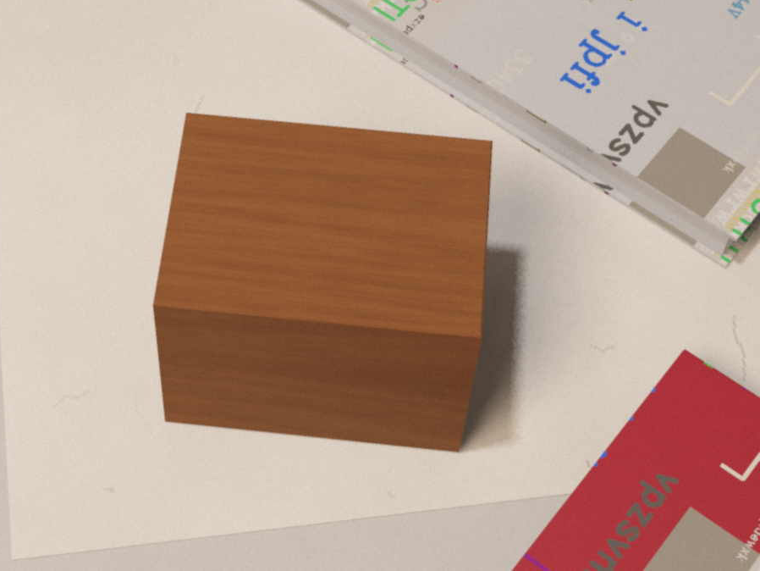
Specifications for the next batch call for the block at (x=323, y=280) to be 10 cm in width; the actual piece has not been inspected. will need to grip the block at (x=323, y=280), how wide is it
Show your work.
Depth ≈ 31.5 cm
Endpoints: (160, 263), (483, 297)
Size in pixels = √((483 − 160)² + (297 − 263)²) = 325 px
Focal length ≈ 1810 px
True size = depth × size in pixels ÷ focal length = 31.5 × 325 ÷ 1810 = 5.7 cm
